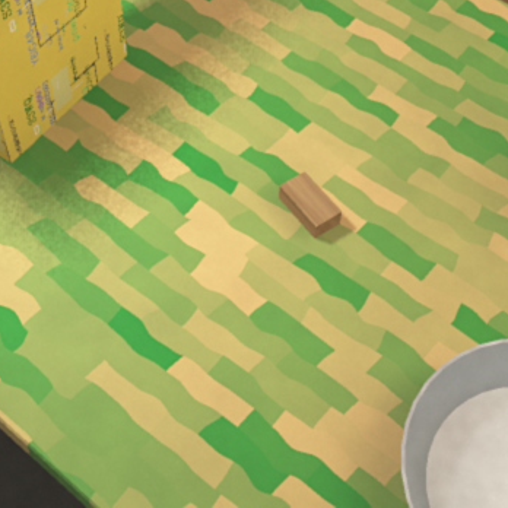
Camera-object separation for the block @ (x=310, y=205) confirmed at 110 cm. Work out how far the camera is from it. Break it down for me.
Depth ≈ 110.0 cm (given)
There's nothing to calculate: the depth is 110.0 cm.
